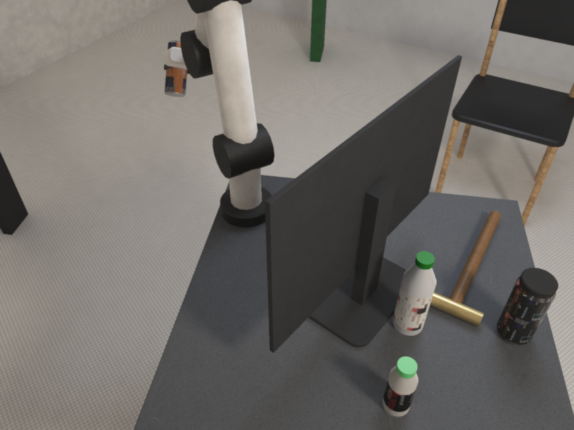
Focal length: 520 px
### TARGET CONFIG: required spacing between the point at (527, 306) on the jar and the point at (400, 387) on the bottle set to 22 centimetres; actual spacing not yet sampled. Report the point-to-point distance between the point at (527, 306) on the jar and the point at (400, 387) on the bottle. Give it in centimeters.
Roughly 26.8 centimetres.

